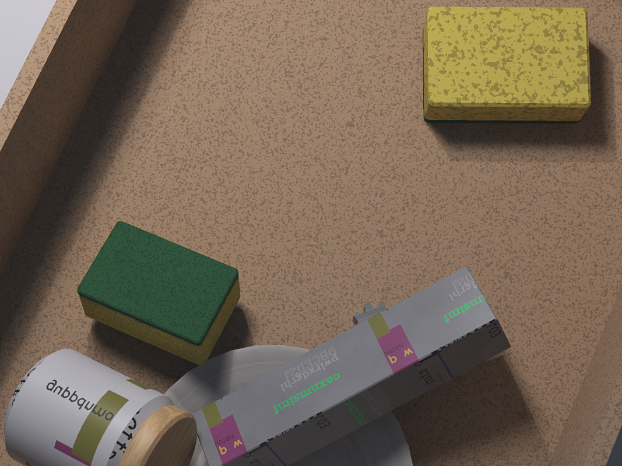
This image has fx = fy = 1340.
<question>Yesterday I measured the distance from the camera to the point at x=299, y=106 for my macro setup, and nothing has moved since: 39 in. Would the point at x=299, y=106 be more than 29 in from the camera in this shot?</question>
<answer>Yes.</answer>
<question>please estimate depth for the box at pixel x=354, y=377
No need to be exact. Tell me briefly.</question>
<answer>34 in.</answer>
